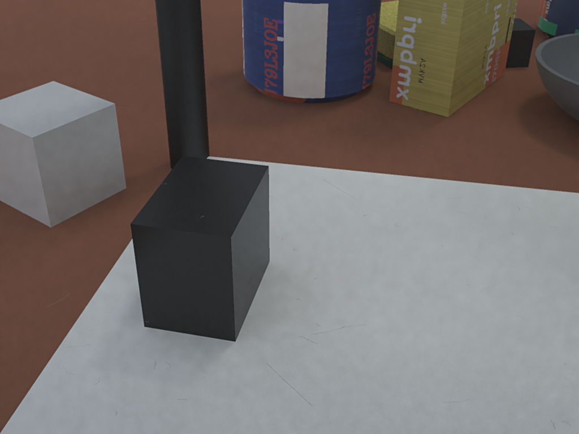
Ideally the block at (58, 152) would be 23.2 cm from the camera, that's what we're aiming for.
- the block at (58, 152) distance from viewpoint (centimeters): 30.7
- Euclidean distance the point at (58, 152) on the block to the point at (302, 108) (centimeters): 17
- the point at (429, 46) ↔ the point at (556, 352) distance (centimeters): 22.1
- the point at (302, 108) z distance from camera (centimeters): 43.2
